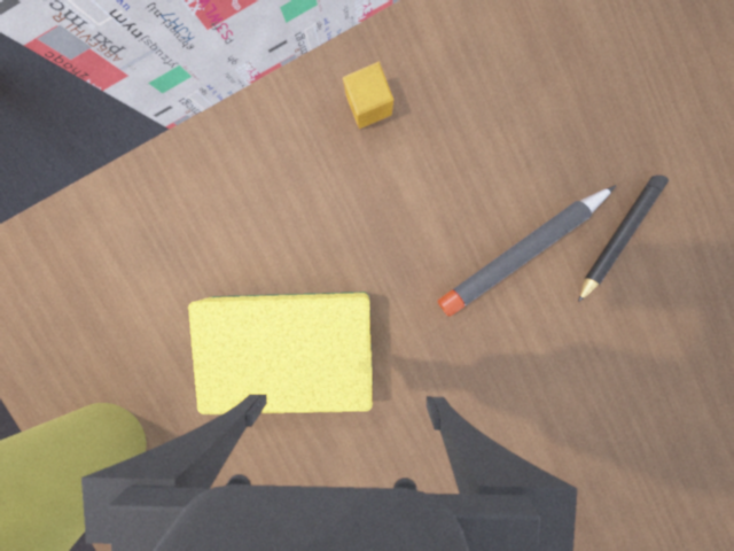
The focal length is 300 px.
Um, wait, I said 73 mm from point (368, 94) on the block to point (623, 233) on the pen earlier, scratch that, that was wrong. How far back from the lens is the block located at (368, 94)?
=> 178 mm
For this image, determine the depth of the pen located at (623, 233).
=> 196 mm
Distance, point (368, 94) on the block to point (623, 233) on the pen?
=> 185 mm
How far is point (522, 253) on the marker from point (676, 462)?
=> 197 mm
